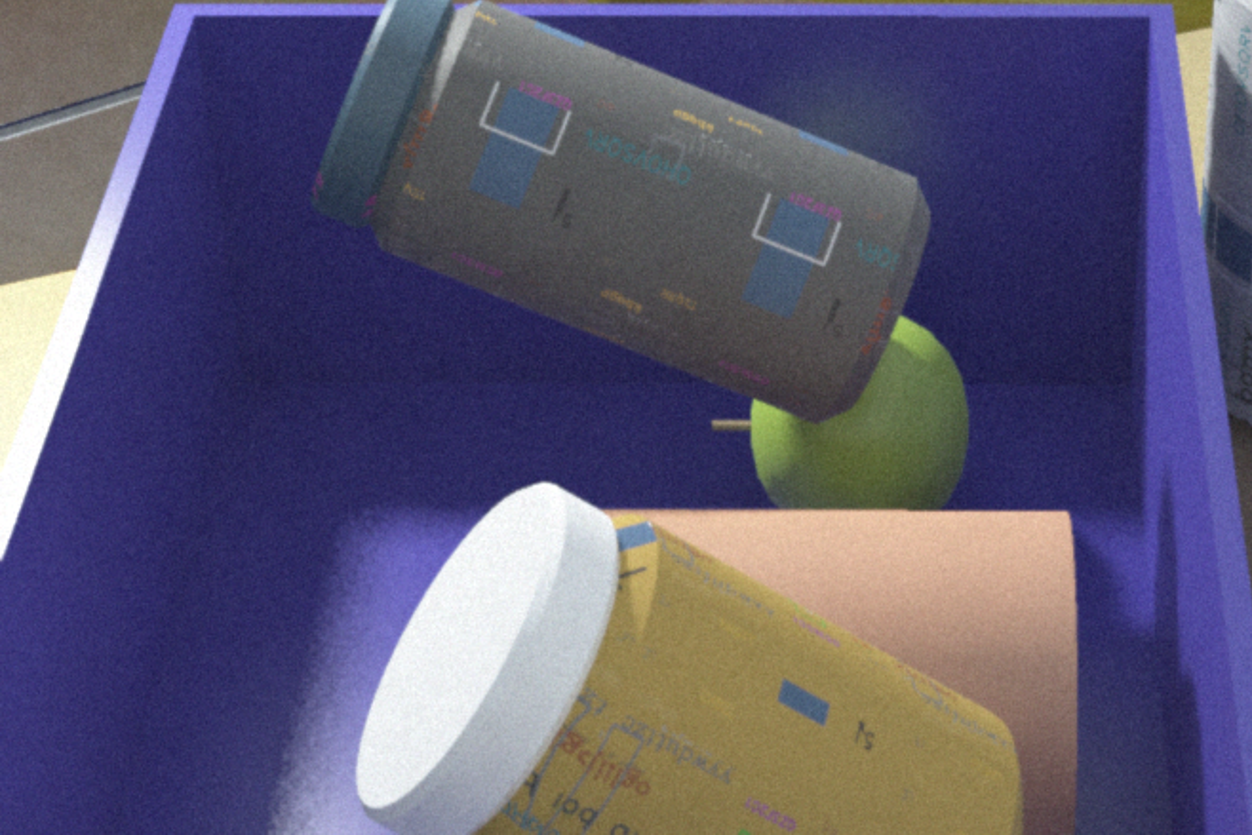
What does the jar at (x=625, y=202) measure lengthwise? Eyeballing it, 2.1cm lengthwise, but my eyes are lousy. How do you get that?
Depth ≈ 77.5 cm
Edge pixels: (348, 90), (898, 315)
Size in the image = √((898 - 348)² + (315 - 90)²) = 594 px
Focal length ≈ 3330 px
Real size = depth · size in the image / focal length = 77.5 · 594 / 3330 = 13.8 cm
